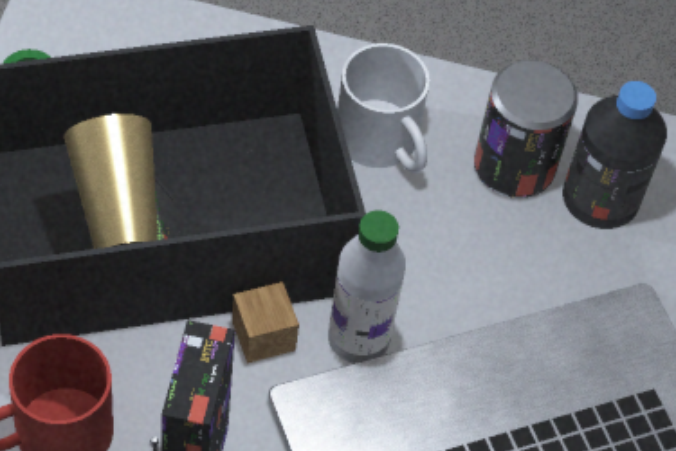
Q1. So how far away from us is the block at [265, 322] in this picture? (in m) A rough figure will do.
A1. 1.5 meters.

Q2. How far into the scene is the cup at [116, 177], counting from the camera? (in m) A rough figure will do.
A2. 1.5 meters.

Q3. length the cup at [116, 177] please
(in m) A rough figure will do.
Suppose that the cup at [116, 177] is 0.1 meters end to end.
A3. 0.1 meters.

